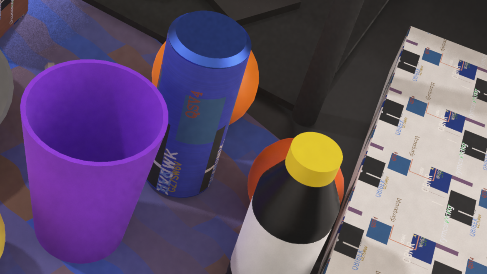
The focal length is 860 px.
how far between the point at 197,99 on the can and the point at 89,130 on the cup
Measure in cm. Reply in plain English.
Taking depth into account, the point at 197,99 on the can and the point at 89,130 on the cup are 8 cm apart.
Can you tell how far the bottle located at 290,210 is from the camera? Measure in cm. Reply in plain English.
The camera depth at the bottle located at 290,210 is 49 cm.
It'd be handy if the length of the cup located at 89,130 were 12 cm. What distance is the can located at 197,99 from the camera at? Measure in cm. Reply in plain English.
The can located at 197,99 is at a depth of 54 cm.
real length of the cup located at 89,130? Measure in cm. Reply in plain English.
The span of the cup located at 89,130 along its longest direction is 13 cm.
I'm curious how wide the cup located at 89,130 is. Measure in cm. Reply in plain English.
The cup located at 89,130 has a width of 8 cm.
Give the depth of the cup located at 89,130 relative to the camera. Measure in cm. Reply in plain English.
The camera depth at the cup located at 89,130 is 56 cm.
